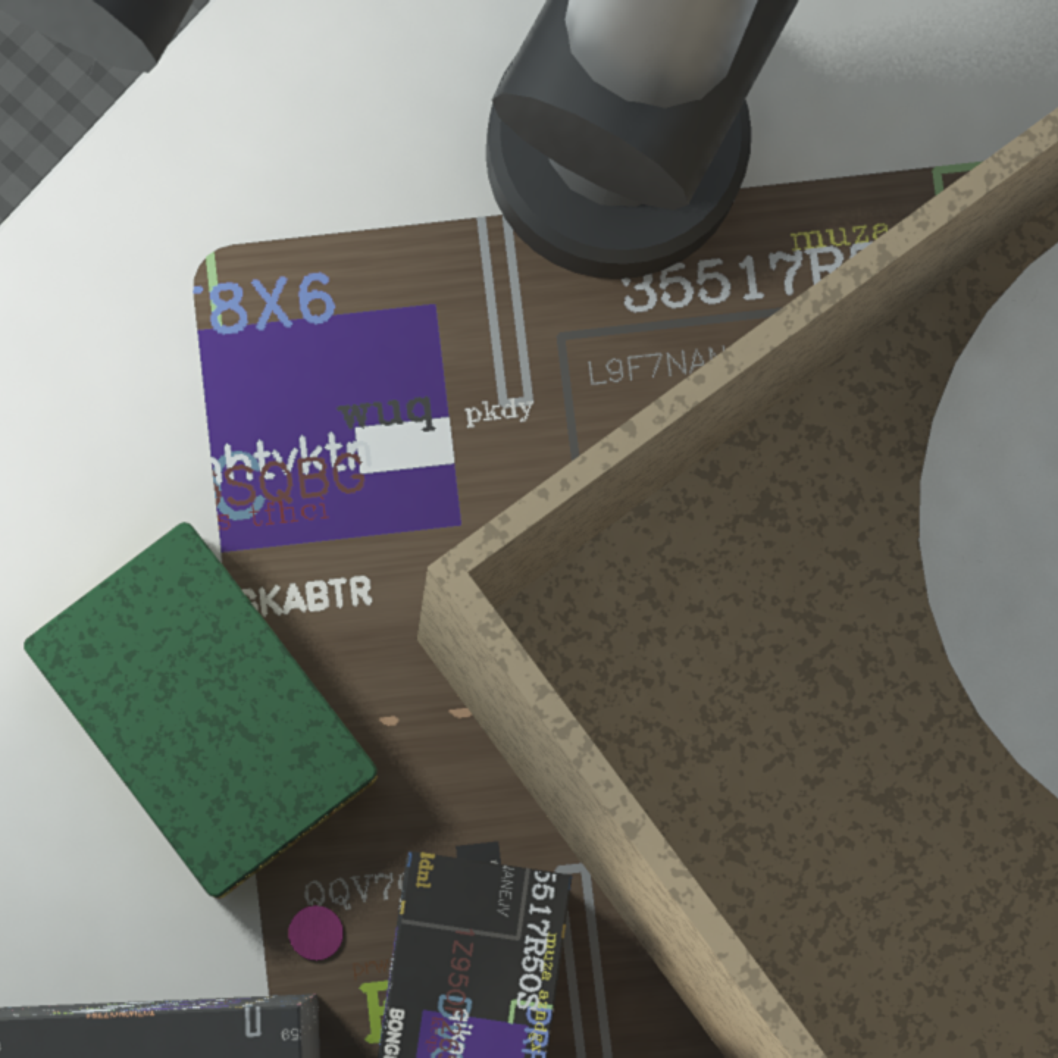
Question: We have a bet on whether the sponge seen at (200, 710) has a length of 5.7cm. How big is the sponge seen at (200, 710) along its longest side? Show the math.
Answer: Distance from the camera: about 115.1 cm
Edge pixels: (103, 580), (298, 839)
Span in the image = sqrt((298 - 103)^2 + (839 - 580)^2) = 324 px
Focal length: about 3370 px
Real span = distance from the camera * span in the image / focal length = 115.1 * 324 / 3370 = 11.1 cm
